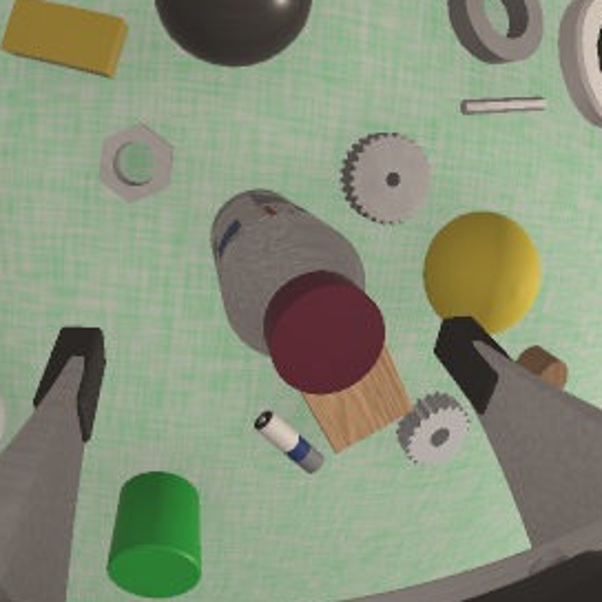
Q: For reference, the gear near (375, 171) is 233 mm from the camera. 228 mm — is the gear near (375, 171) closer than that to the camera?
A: no
